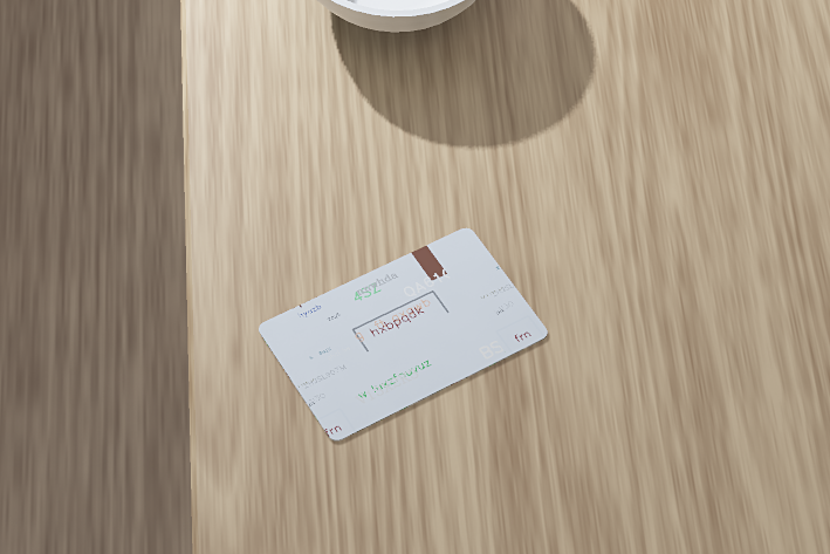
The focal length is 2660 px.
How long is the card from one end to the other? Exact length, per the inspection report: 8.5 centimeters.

8.5 centimeters

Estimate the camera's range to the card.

approx. 91.4 centimeters

